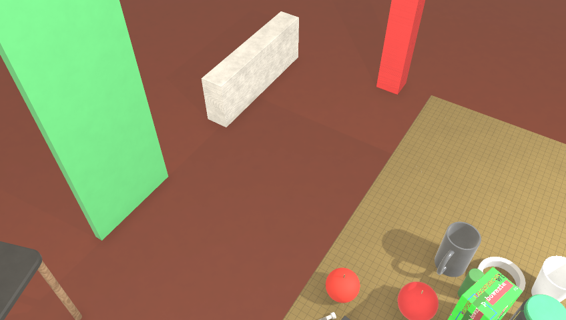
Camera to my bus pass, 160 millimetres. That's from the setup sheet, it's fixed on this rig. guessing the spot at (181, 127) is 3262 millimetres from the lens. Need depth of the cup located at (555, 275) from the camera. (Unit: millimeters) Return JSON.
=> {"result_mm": 1013}
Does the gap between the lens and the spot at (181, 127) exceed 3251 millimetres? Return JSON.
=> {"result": false}
